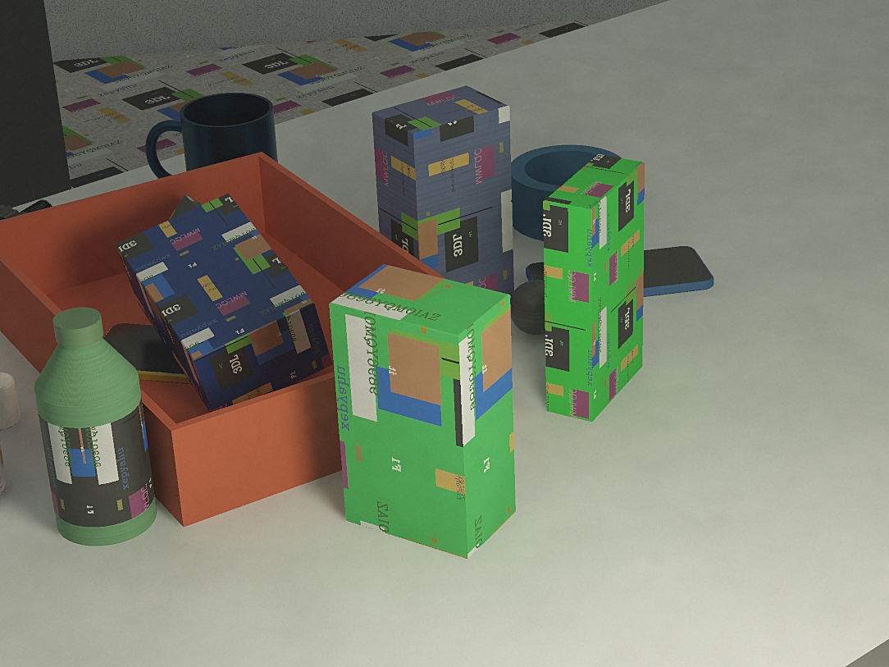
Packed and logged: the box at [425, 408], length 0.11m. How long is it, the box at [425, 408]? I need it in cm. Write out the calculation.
True size ≈ 11.0 cm (given)
There's nothing to calculate: the length is 11.0 cm.
